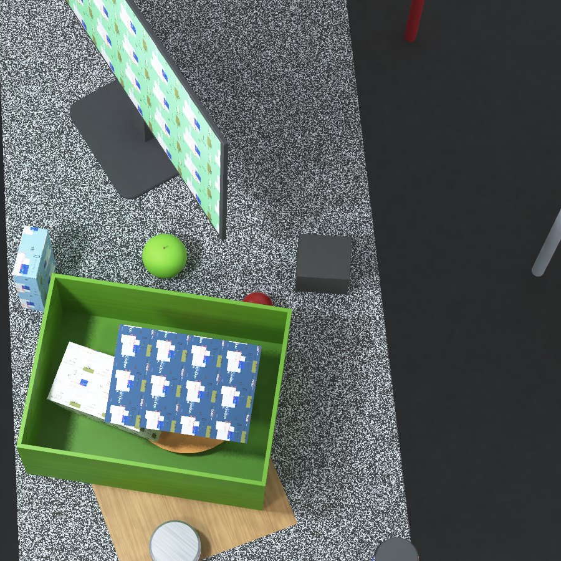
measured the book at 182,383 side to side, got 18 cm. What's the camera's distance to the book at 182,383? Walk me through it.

Physical size = 18.0 cm, as given
Endpoints: (175, 432), (190, 334)
Size in the image = √((190 - 175)² + (432 - 334)²) = 99 px
Focal length ≈ 1740 px
Distance = focal length · physical size / size in the image = 1740 · 18.0 / 99 = 316.4 cm
